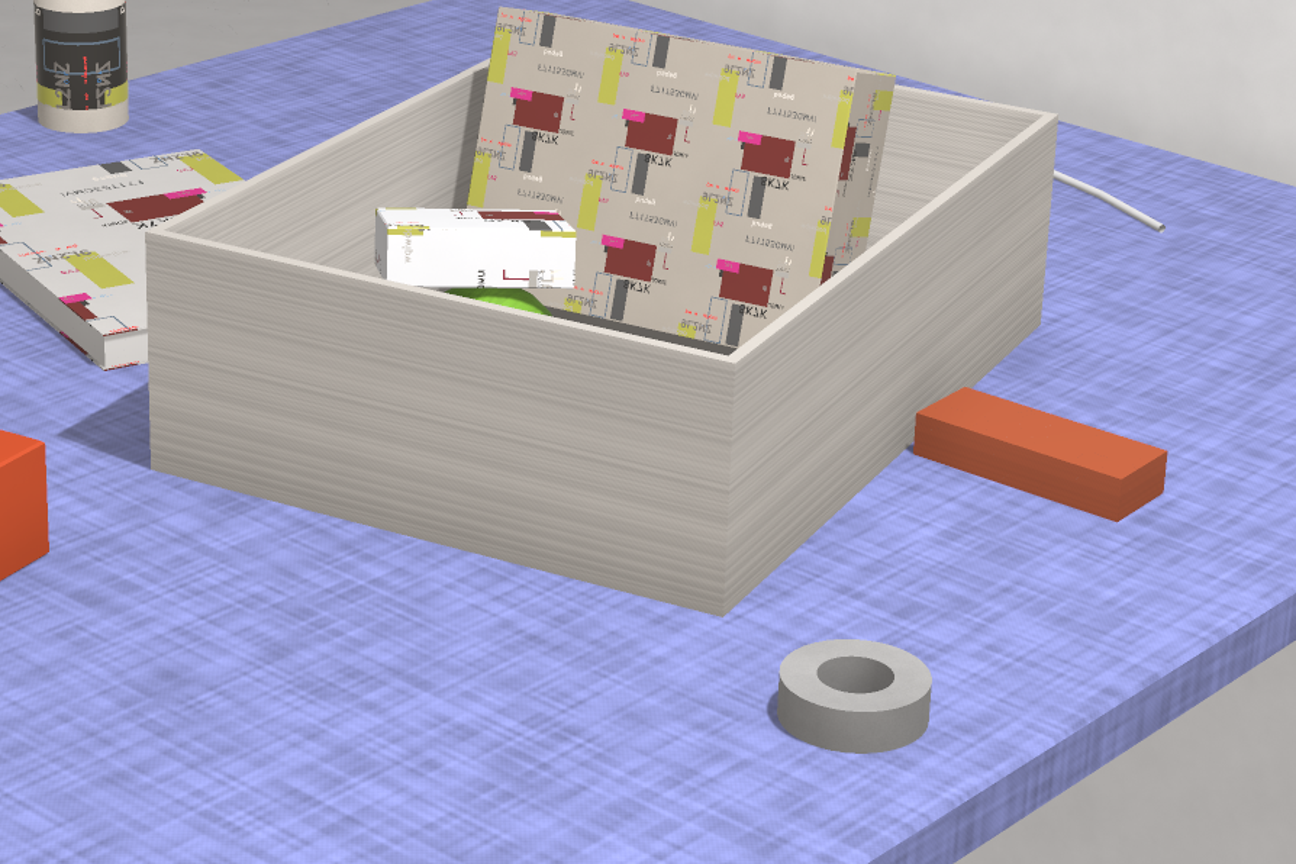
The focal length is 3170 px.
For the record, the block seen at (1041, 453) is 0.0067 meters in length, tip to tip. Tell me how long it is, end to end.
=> I think there's been a mix-up: it looks like 0.12 meters, not 0.0067 meters.
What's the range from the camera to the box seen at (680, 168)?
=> 1.63 meters
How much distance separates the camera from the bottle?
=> 1.93 meters
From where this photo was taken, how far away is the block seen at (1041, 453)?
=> 1.51 meters
